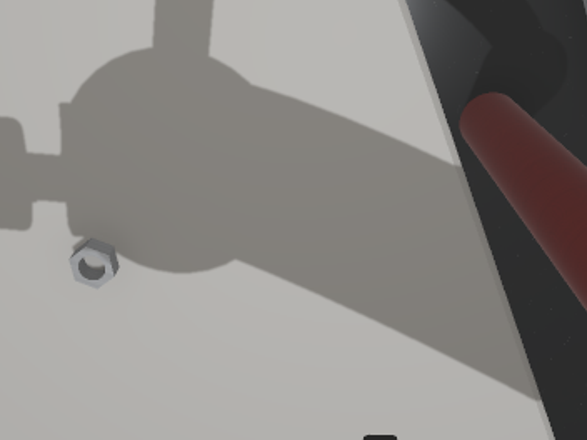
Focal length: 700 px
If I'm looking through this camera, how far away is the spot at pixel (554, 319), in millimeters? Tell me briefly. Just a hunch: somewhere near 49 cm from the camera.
Looks like 1289 millimetres.

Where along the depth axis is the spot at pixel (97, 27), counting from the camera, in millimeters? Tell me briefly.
Around 188 millimetres.

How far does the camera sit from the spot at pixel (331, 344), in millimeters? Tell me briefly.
About 227 millimetres.

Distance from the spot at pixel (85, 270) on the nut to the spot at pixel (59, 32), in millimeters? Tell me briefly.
That's roughly 72 millimetres.

